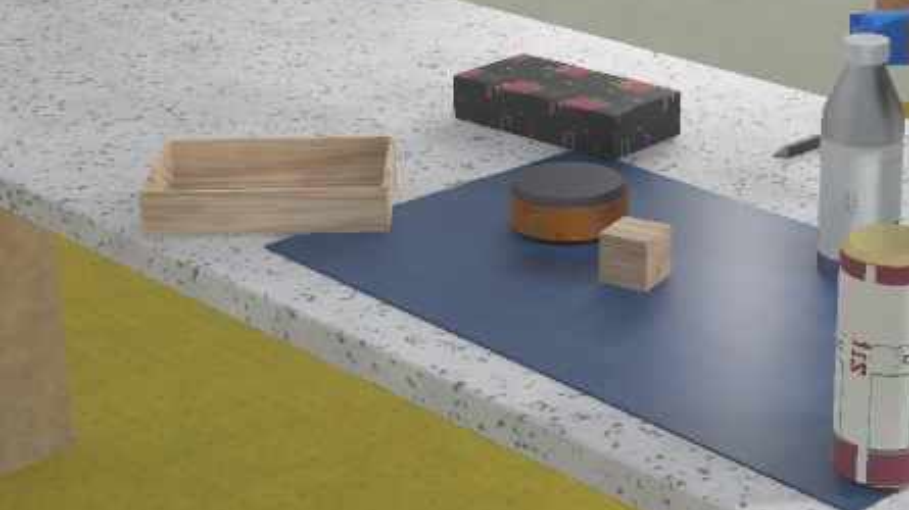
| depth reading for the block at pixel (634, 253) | 1.28 meters |
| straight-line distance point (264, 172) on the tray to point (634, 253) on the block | 0.35 meters |
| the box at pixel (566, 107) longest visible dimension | 0.19 meters |
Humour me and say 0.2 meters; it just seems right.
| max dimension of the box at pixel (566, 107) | 0.19 meters |
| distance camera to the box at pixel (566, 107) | 1.55 meters |
